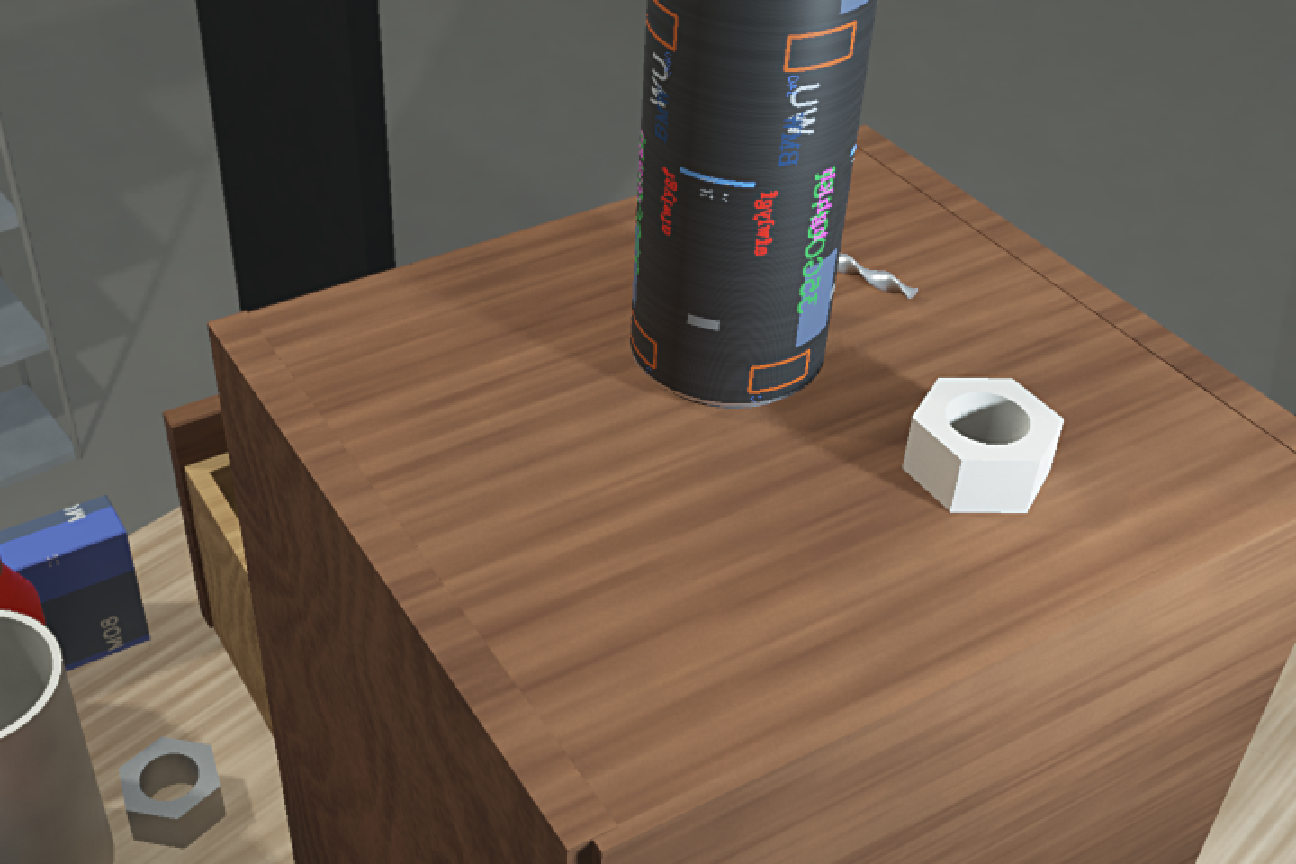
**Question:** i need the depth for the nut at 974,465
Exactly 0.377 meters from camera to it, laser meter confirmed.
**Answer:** 0.377 meters.

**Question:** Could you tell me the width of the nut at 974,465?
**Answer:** Approximately 0.034 meters.

